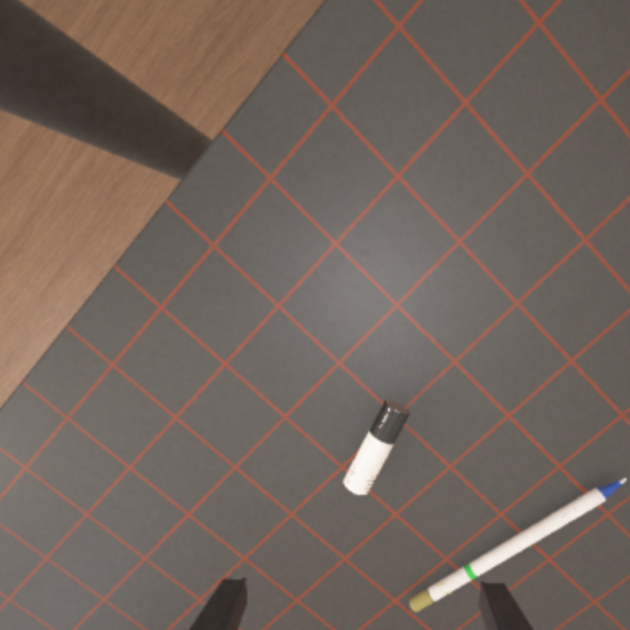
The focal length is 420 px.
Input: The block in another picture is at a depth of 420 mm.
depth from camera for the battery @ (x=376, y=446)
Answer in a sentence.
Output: In camera coordinates, the battery @ (x=376, y=446) has a depth of 200 mm.
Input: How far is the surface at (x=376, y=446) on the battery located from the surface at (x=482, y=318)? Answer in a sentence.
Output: Going straight from the surface at (x=376, y=446) on the battery to the surface at (x=482, y=318) covers 83 mm.
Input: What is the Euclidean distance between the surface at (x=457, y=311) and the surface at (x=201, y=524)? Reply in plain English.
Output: Straight-line distance, the surface at (x=457, y=311) to the surface at (x=201, y=524): 186 mm.
